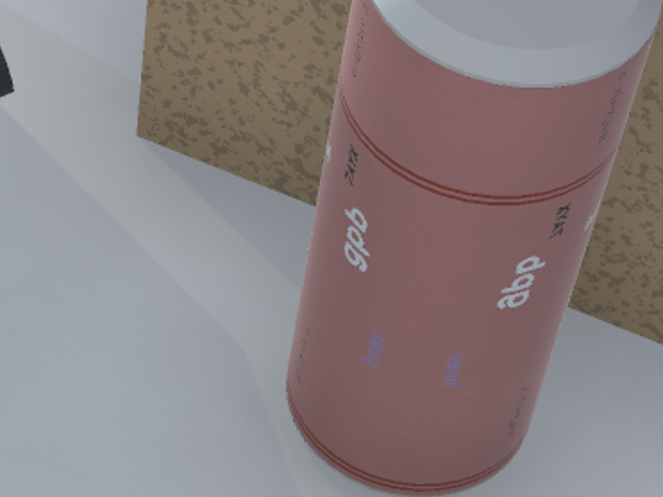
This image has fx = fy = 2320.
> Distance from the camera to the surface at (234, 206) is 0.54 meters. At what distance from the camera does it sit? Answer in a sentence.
The distance from the camera to the surface at (234, 206) is 0.54 meters.
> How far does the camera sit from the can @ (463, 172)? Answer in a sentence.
The camera sees the can @ (463, 172) at a depth of 0.41 meters.
